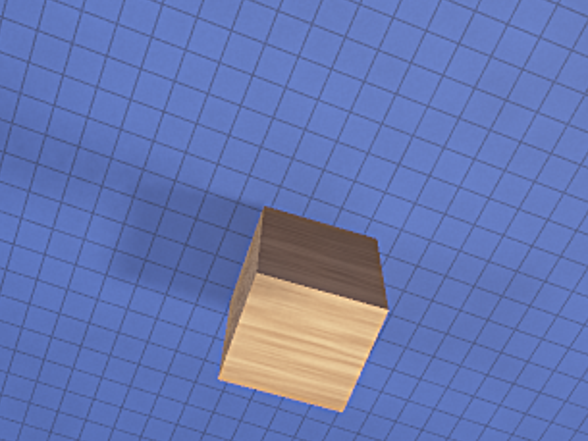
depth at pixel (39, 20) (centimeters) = 17.3
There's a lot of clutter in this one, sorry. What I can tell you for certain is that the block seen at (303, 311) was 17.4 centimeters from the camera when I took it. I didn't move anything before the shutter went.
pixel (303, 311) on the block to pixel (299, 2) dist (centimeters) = 7.1
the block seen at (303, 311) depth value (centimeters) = 17.4
